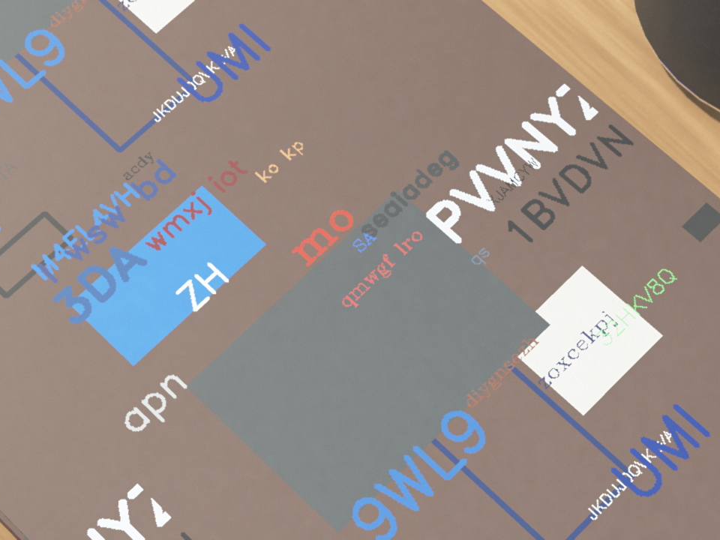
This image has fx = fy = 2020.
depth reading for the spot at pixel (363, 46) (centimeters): 44.4
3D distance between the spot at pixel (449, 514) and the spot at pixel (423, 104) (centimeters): 9.2
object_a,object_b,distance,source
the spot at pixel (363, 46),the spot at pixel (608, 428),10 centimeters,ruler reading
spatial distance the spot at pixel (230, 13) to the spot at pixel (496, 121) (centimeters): 6.3
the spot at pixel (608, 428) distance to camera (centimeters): 40.4
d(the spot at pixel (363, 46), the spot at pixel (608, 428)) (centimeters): 10
